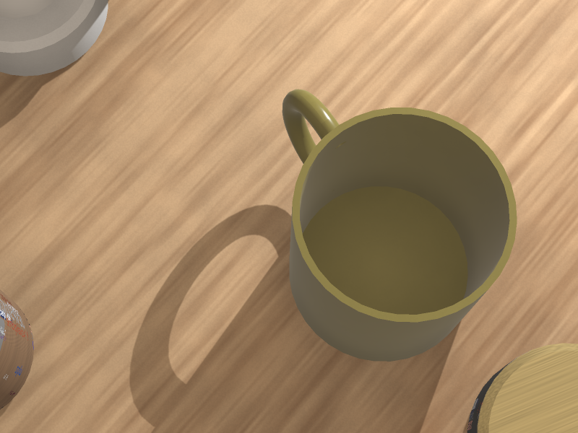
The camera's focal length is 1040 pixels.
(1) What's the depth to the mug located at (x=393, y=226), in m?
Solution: 0.513
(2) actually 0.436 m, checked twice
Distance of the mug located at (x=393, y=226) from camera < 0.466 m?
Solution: Yes
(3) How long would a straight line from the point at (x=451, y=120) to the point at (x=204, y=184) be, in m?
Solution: 0.124
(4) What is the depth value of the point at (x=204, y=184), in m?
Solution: 0.444
